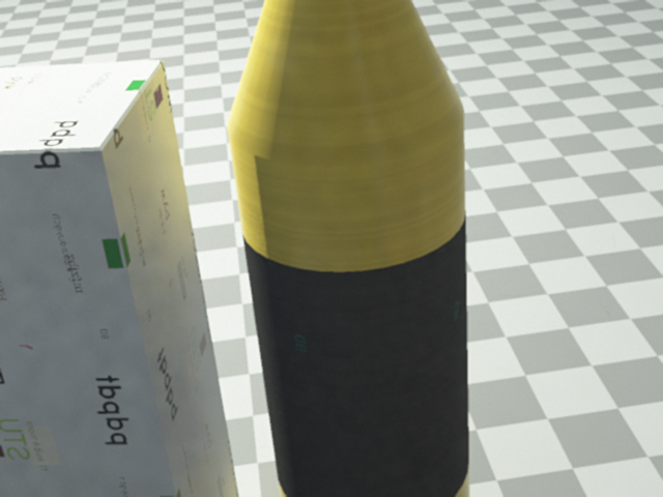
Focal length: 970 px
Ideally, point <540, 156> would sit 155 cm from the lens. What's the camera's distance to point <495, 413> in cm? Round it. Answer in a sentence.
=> That's 46 cm.
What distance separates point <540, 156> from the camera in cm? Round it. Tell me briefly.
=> 70 cm.
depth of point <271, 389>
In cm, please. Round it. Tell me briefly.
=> 34 cm, roughly.
